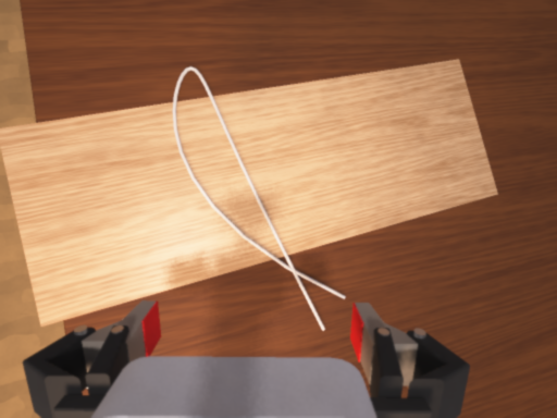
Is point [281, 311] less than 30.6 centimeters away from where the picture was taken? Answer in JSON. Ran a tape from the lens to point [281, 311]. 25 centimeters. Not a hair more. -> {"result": true}
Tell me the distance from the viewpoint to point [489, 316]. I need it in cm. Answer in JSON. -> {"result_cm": 29.3}
